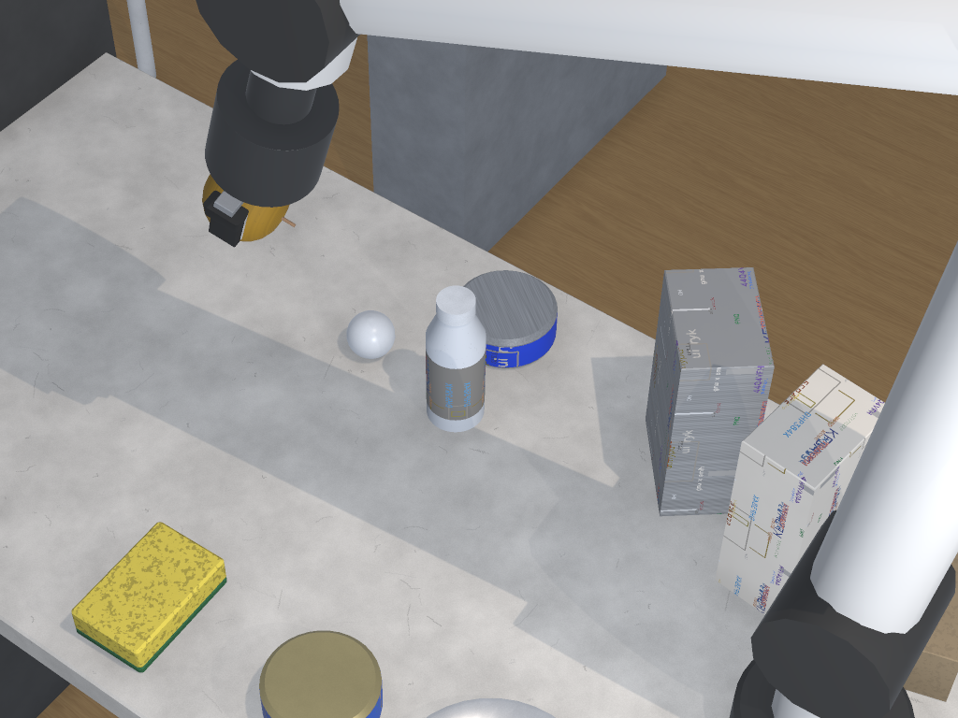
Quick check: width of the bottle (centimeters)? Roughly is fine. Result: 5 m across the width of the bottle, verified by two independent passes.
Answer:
About 5 cm, going by the photo. Is 5 m a typo?
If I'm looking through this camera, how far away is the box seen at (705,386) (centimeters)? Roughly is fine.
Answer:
That's 130 cm.
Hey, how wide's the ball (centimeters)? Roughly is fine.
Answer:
It's about 4 cm across.
